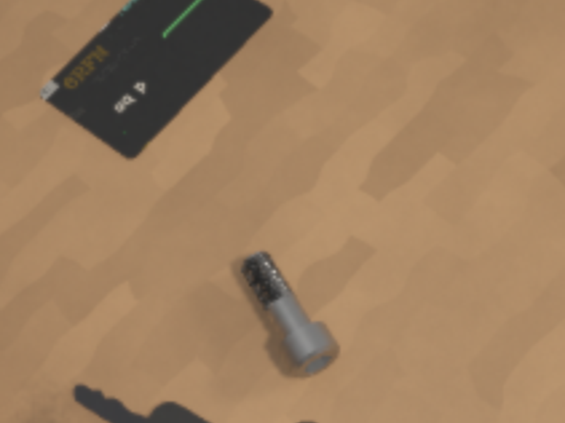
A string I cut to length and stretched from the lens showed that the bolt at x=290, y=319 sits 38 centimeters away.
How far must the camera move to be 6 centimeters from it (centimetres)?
32 centimeters
